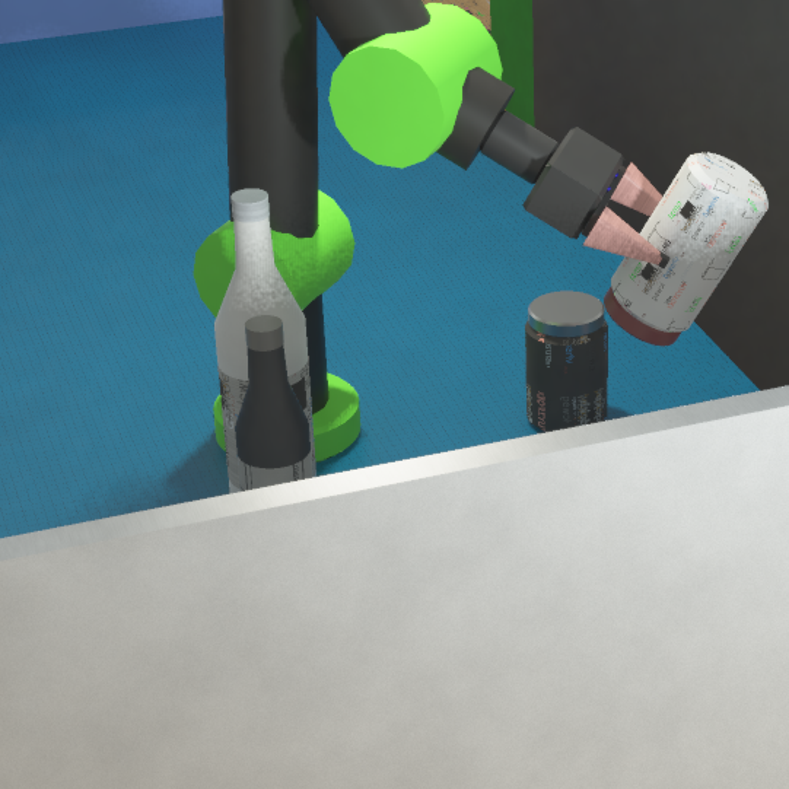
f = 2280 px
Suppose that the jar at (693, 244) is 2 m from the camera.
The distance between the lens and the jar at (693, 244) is 2 m.
